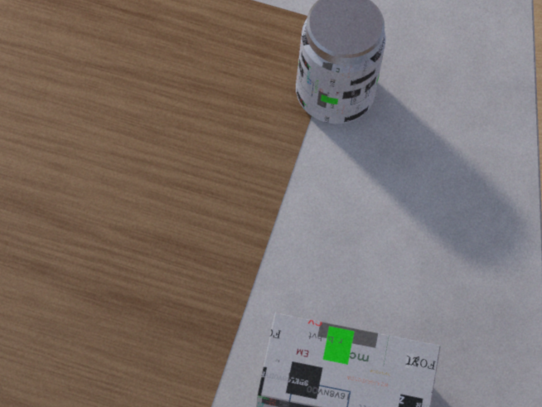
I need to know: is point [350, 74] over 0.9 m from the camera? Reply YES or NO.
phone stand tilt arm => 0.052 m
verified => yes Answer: YES.
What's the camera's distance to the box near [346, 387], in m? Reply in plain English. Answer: Estimated at 1.28 m.
